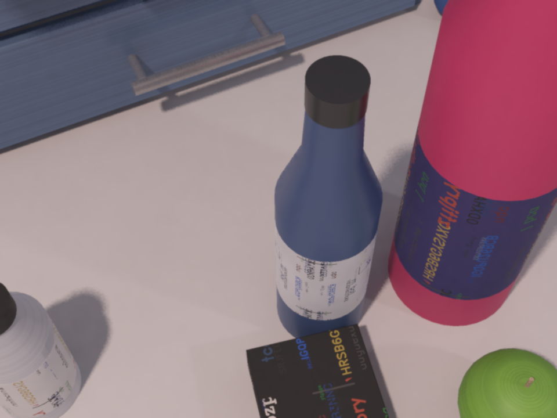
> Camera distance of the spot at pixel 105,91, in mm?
~612 millimetres
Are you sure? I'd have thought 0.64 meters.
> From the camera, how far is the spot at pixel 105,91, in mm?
~612 millimetres
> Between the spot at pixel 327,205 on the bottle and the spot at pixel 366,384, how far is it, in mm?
~143 millimetres
